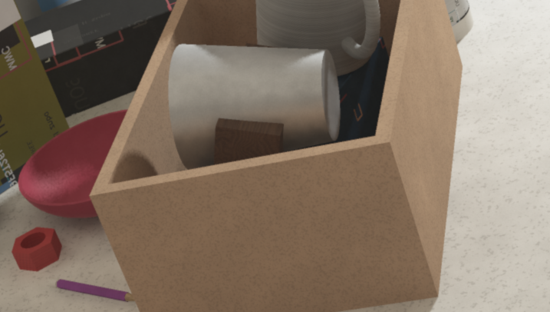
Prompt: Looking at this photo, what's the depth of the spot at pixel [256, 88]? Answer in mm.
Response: 1025 millimeters

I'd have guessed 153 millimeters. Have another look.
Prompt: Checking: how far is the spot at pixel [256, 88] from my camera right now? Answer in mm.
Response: 1025 millimeters

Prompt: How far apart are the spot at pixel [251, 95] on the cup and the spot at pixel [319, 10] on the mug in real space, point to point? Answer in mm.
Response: 100 millimeters

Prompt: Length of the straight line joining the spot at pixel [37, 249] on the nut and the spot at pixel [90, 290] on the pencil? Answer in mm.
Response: 73 millimeters

